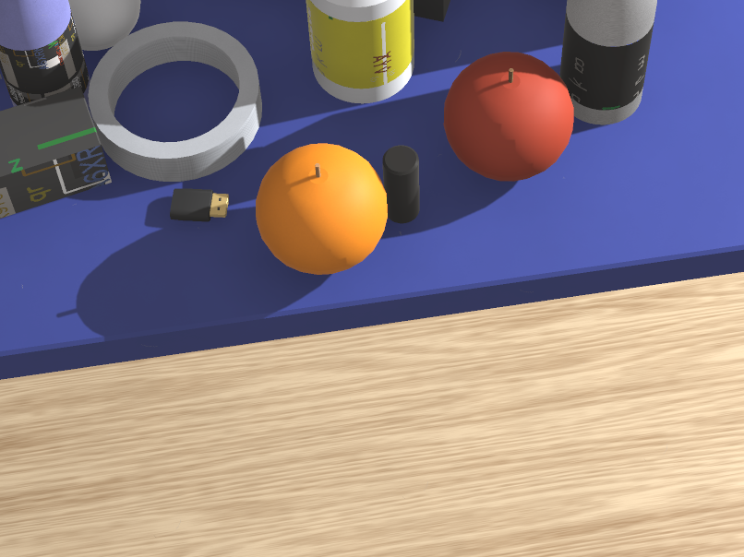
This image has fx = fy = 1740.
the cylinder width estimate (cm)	2
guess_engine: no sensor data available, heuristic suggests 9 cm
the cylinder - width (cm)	2
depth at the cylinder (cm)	95
